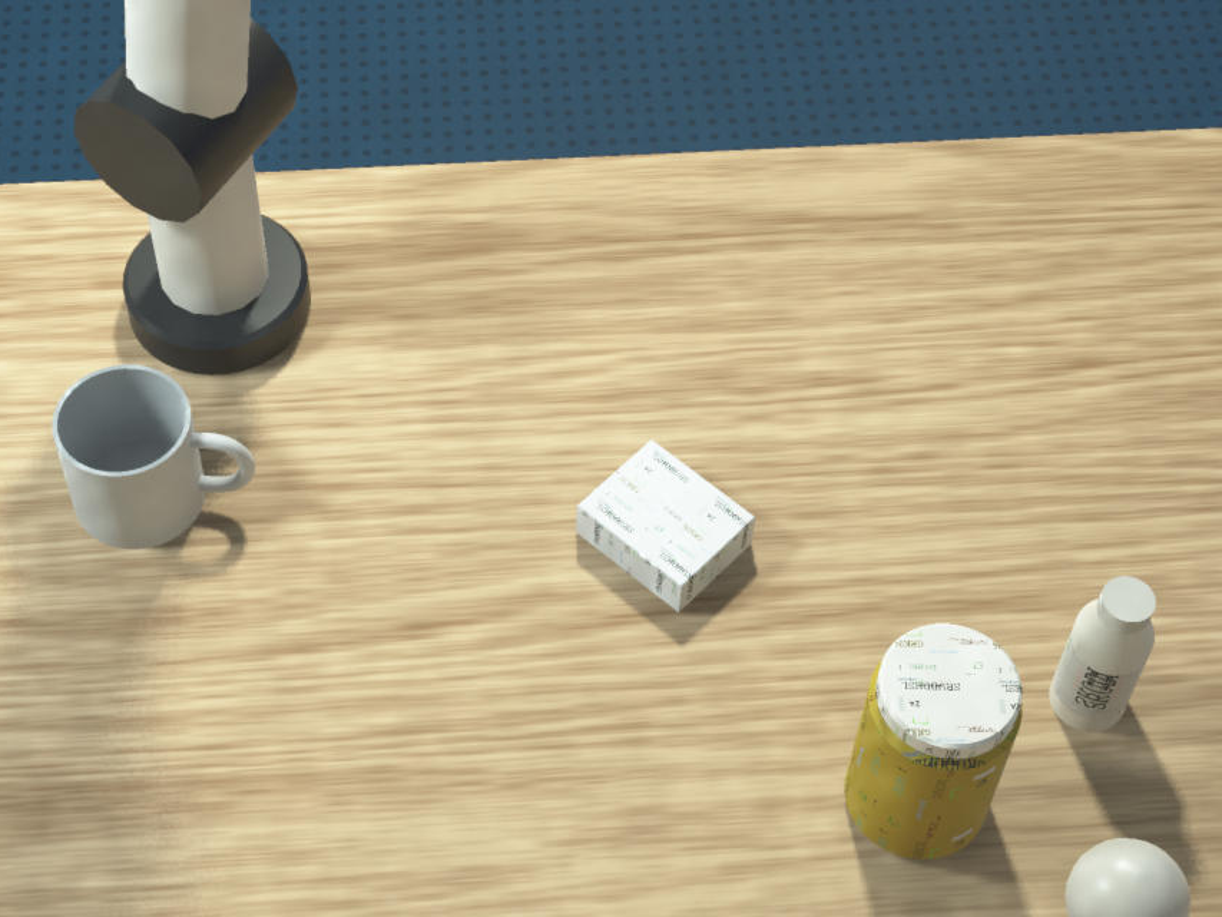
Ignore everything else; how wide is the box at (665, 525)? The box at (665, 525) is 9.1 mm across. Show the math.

9.1 mm can't be right, so I'll go by the picture.
Distance from the camera ≈ 140.3 cm
Opposite edges: (608, 479), (723, 569)
Size in pixels = sqrt((723 - 608)^2 + (569 - 479)^2) = 146 px
Focal length ≈ 2280 px
Actual size = distance from the camera * size in pixels / focal length = 140.3 * 146 / 2280 = 9.0 cm
